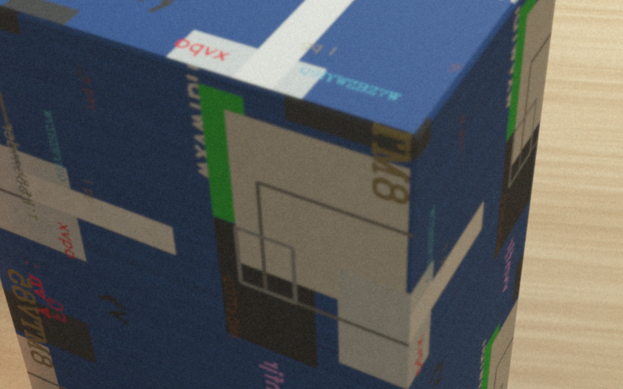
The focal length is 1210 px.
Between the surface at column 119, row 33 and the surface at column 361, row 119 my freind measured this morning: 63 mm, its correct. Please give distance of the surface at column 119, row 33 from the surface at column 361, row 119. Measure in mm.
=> 63 mm
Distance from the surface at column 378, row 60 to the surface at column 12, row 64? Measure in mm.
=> about 93 mm
